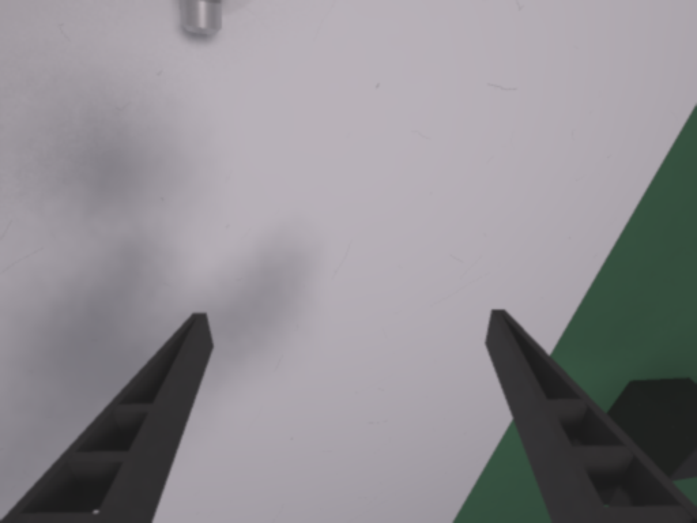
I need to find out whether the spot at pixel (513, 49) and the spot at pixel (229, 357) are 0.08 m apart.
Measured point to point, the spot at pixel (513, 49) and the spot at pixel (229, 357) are 0.25 m apart.
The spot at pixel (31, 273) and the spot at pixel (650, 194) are 1.43 m apart.
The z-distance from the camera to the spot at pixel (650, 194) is 1.23 m.
